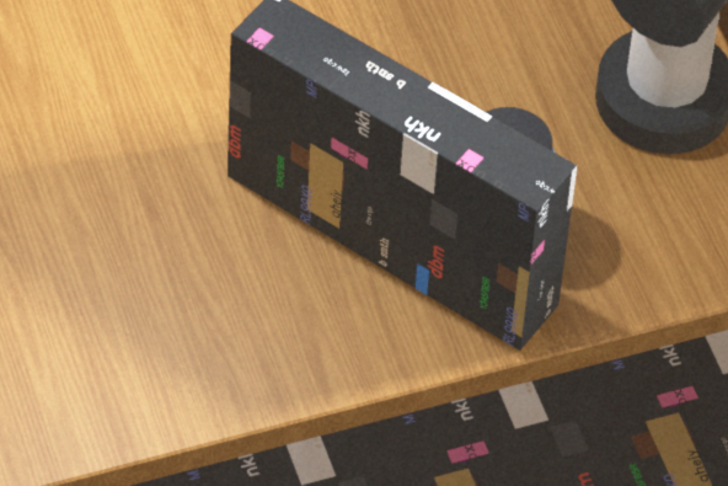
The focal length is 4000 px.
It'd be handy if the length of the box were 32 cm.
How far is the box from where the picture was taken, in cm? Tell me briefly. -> The camera is separated from the box by 301 cm.
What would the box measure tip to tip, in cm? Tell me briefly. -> The overall length of the box works out to 30 cm.
